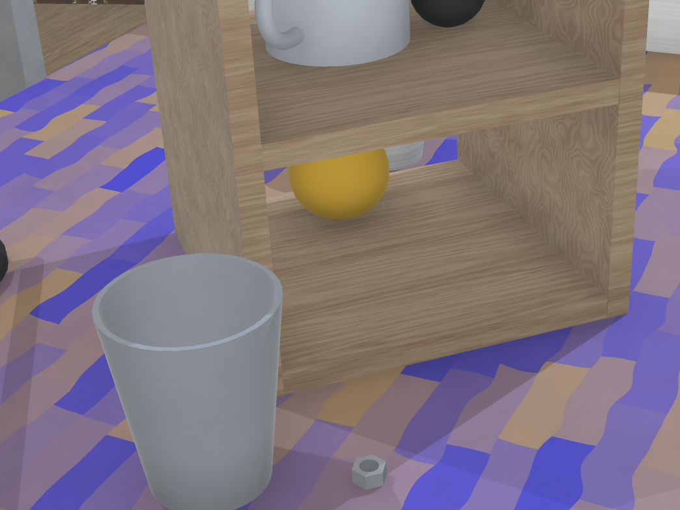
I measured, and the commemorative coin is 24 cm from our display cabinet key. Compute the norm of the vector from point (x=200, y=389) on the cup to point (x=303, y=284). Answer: Close to 22.5 cm.
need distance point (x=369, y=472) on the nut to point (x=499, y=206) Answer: Around 29.7 cm.
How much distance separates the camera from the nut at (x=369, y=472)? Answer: It's roughly 62.5 cm from the lens.
